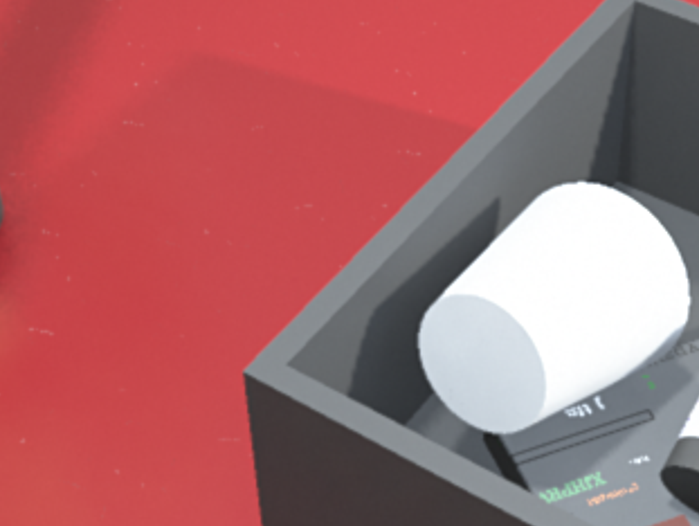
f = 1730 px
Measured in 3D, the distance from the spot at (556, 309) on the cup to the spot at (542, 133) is 0.126 m.
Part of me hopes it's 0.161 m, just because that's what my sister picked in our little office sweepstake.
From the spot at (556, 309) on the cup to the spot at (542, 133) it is 0.126 m.
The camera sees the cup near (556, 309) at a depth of 0.692 m.
